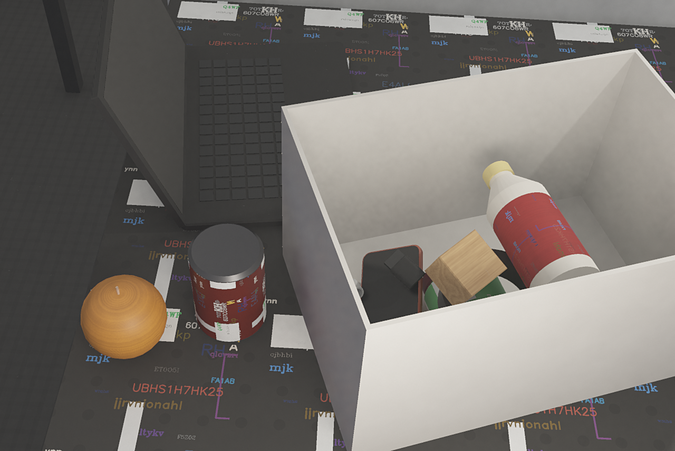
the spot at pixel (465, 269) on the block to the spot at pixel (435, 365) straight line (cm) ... 9.9
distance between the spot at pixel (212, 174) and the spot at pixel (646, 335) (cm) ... 52.4
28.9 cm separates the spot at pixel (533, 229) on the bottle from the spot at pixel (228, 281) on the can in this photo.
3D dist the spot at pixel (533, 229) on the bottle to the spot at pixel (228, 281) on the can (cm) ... 28.9
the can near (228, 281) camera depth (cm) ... 79.9
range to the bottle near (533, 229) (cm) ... 78
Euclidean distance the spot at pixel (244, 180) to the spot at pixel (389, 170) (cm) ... 20.3
